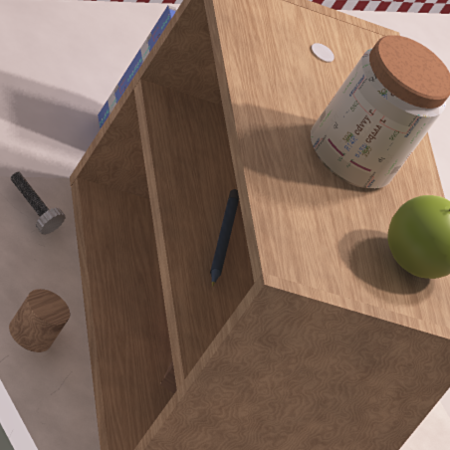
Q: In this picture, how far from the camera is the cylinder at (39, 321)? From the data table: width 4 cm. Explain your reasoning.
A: Real size = 4.0 cm (as stated)
Opposite edges: (20, 308), (58, 333)
Apparent size = √((58 - 20)² + (333 - 308)²) = 45 px
Focal length ≈ 2620 px
Distance from the camera = focal length × real size / apparent size = 2620 × 4.0 / 45 = 232.9 cm
